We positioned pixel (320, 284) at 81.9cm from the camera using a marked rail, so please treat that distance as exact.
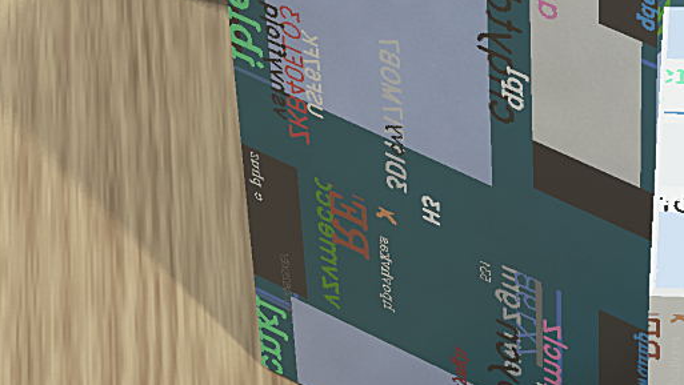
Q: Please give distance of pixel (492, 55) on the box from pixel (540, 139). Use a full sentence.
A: Pixel (492, 55) on the box and pixel (540, 139) are 2.1cm apart.
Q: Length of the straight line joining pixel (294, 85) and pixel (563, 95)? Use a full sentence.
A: Measured point to point, pixel (294, 85) and pixel (563, 95) are 7.7cm apart.
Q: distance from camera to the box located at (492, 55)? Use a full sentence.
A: The range from the camera to the box located at (492, 55) is 73.1cm.
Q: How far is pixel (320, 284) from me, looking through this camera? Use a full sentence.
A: The camera depth at pixel (320, 284) is 81.9cm.
